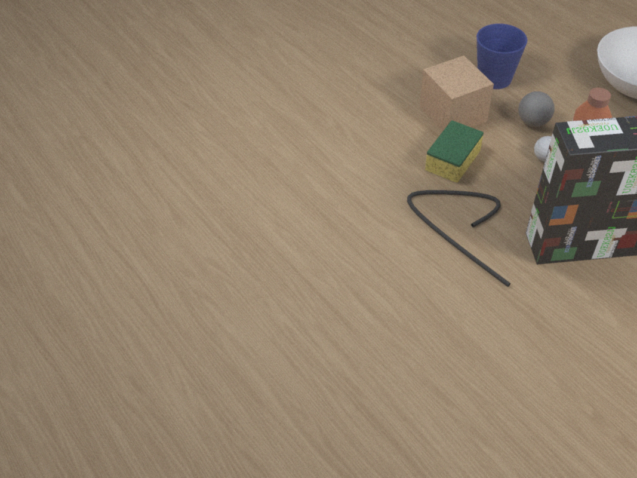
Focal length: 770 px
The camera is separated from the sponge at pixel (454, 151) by 116.8 cm.
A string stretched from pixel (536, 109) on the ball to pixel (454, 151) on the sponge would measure 16.5 cm.
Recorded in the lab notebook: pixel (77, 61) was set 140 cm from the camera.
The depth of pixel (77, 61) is 140 cm.
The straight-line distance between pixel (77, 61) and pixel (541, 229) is 87.8 cm.
